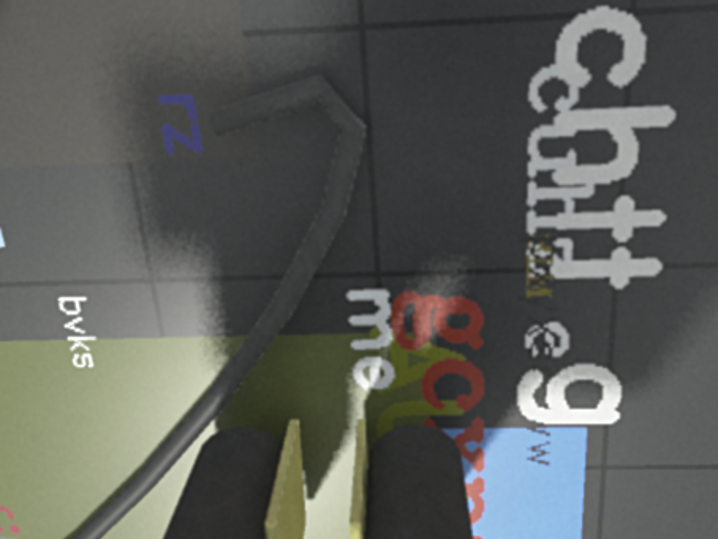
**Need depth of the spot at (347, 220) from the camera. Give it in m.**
In camera coordinates, the spot at (347, 220) has a depth of 0.095 m.

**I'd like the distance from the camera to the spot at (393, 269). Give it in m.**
Along the camera's viewing axis, the spot at (393, 269) is 0.096 m out.

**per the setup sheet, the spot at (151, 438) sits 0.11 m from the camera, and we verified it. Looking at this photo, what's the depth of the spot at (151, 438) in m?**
The scene depth at the spot at (151, 438) is 0.11 m.

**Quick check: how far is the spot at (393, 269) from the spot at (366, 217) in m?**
A straight line from the spot at (393, 269) to the spot at (366, 217) would be 0.008 m long.

